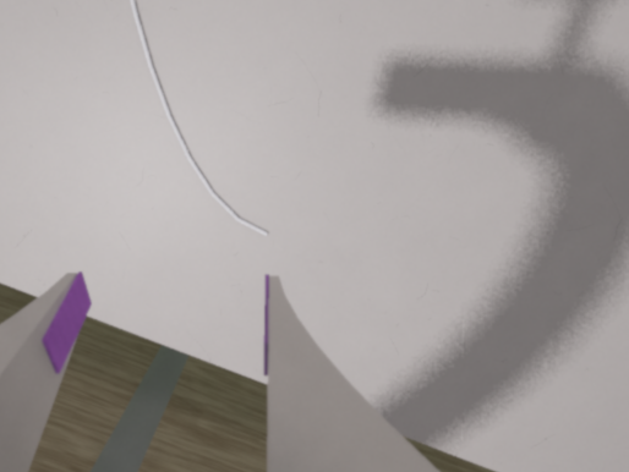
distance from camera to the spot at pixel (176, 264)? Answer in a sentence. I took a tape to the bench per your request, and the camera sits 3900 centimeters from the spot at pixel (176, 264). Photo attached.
It looks closer to 39.1 centimeters, so I'd double-check that 3900 centimeters.
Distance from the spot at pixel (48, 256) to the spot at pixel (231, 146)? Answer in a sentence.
I get 20 centimeters.
